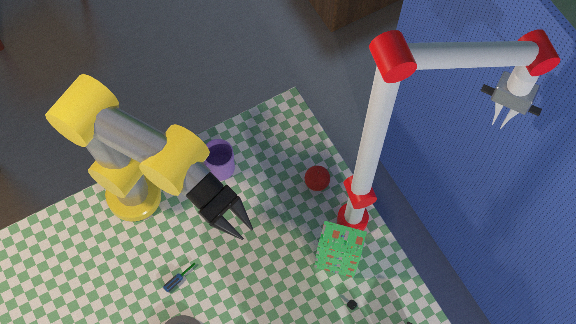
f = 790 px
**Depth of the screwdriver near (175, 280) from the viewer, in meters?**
About 1.89 m.

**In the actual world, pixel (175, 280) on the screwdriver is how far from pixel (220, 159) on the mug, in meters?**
About 0.34 m.

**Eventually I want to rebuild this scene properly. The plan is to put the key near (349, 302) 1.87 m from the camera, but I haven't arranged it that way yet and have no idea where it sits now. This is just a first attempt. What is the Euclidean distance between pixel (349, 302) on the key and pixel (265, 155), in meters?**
About 0.44 m.

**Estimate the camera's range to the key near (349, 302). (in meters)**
About 1.9 m.

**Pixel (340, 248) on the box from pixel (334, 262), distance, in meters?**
About 0.09 m.

